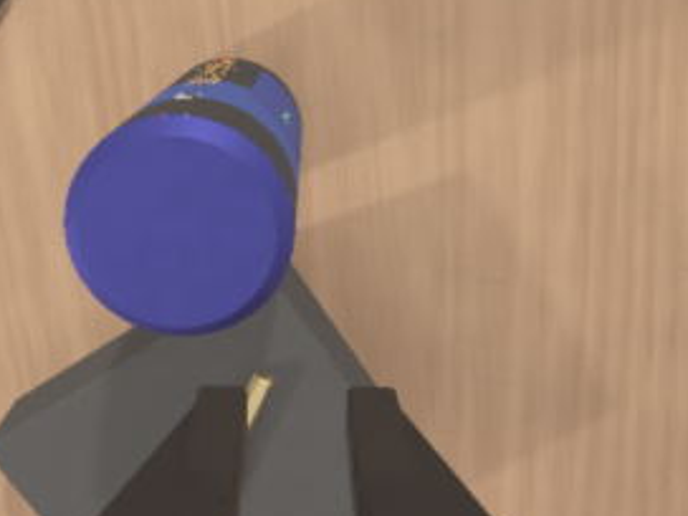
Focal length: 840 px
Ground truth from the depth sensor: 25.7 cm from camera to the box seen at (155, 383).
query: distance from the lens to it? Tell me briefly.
The range from the camera to the box seen at (155, 383) is 25.7 cm.

